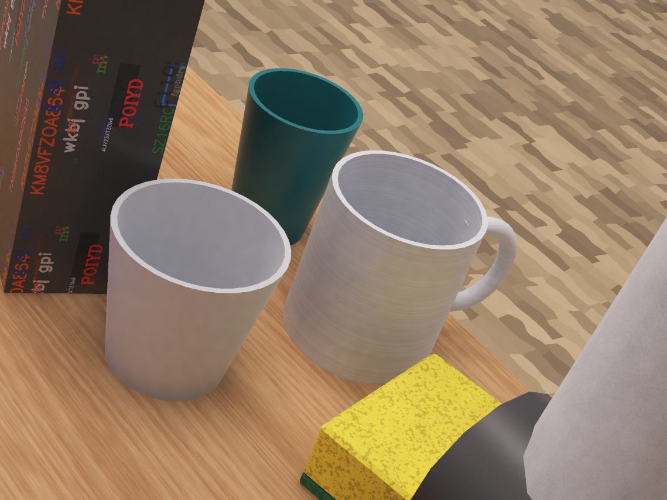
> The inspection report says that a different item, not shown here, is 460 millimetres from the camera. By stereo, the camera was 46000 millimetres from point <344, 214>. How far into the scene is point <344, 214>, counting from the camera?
I think there's been a mix-up: it looks like 611 millimetres, not 46000 millimetres.
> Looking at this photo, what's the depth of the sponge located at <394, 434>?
About 570 millimetres
